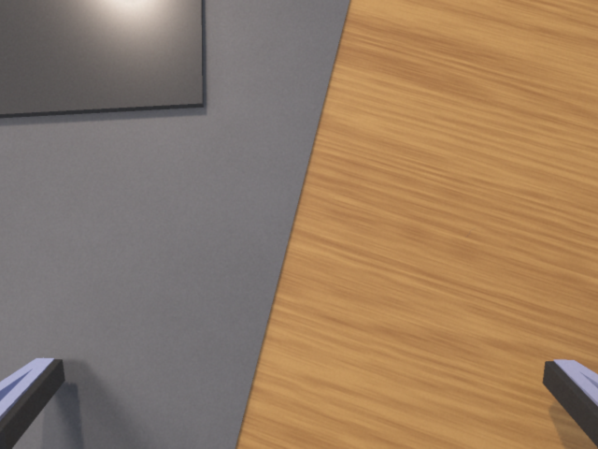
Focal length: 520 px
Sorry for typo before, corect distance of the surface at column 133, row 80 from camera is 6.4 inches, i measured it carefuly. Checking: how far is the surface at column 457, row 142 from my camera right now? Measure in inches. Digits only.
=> 6.5
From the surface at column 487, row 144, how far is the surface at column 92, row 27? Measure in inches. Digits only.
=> 5.2
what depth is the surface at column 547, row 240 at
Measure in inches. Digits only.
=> 6.2
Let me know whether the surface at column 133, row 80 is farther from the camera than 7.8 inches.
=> No.
